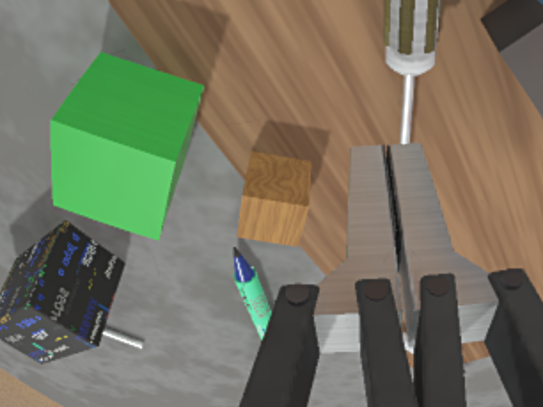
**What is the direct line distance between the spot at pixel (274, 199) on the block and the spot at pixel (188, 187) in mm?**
~54 mm.

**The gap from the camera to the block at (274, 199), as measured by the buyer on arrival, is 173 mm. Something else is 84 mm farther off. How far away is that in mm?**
257 mm.

